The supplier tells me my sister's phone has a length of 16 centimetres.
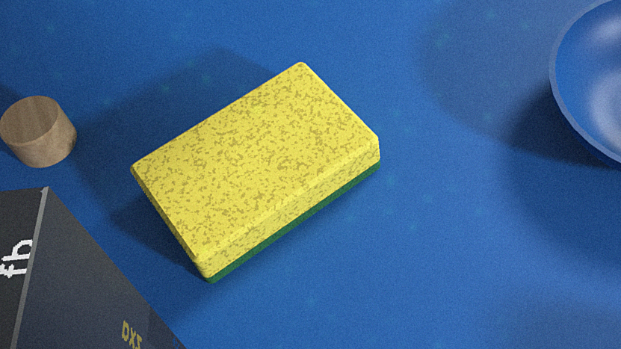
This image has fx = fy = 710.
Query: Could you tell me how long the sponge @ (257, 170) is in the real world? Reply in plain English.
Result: 10.2 centimetres.
